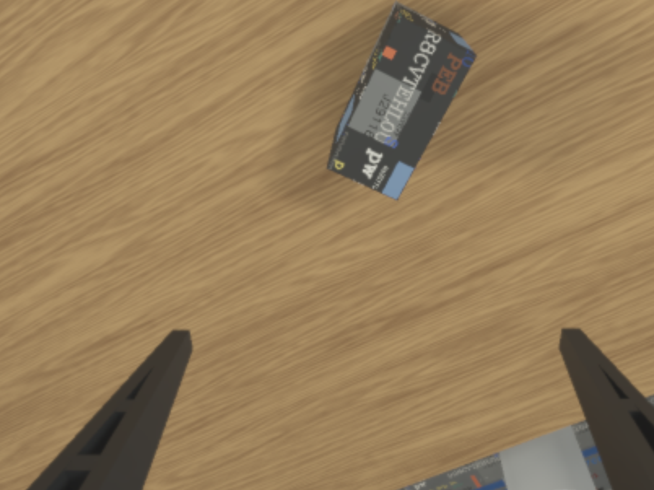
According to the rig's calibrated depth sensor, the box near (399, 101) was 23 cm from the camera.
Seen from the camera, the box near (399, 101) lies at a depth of 23 cm.
